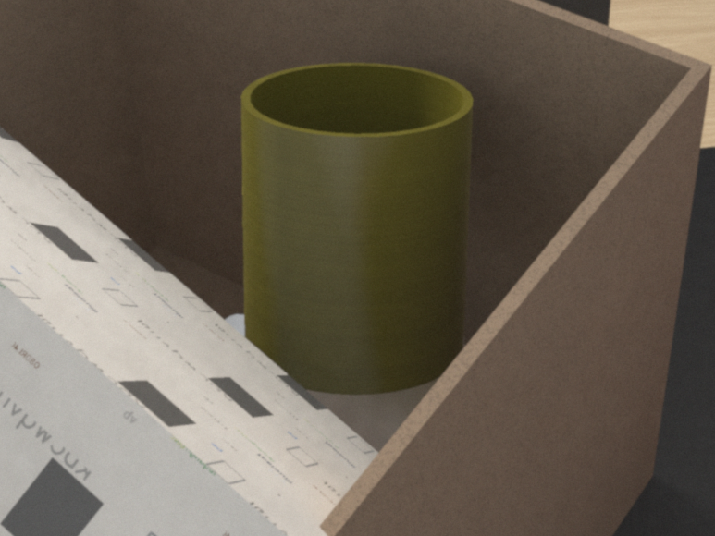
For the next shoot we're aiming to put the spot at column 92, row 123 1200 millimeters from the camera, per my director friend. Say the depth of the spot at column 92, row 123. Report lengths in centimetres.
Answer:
76.3cm
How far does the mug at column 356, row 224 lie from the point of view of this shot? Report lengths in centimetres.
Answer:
59.1cm
